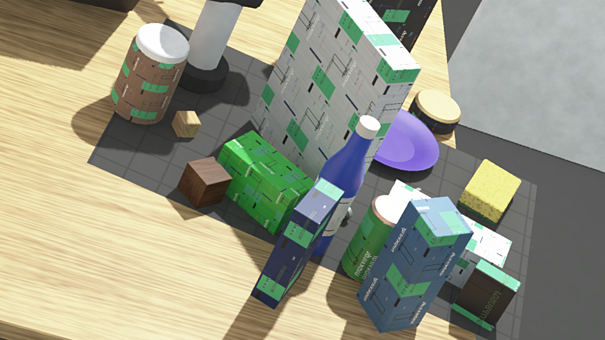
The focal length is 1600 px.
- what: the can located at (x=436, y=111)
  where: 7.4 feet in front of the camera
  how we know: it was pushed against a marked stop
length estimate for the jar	0.4 feet
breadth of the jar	0.2 feet
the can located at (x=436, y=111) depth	7.4 feet
